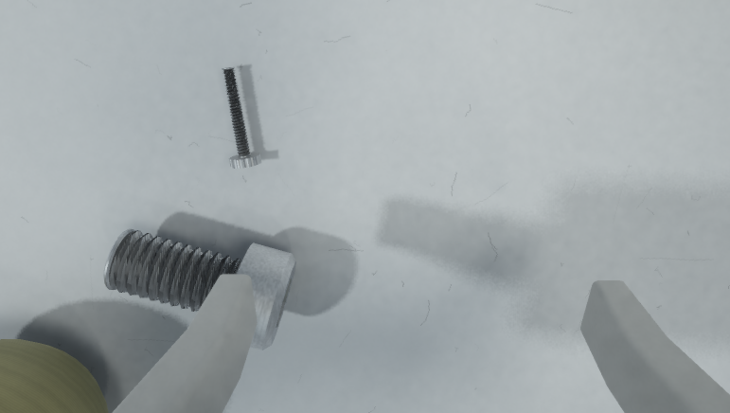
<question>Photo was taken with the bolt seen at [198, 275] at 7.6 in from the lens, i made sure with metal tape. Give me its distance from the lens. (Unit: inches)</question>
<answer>7.6</answer>
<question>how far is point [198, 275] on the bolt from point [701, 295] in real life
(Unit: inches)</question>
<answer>8</answer>
